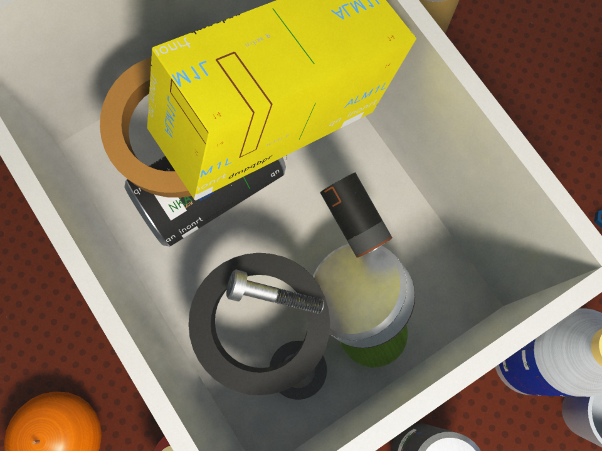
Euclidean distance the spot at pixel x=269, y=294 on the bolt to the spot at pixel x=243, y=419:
17 centimeters
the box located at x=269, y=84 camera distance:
42 centimeters
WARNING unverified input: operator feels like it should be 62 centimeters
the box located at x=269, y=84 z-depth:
42 centimeters
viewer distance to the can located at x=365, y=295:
55 centimeters
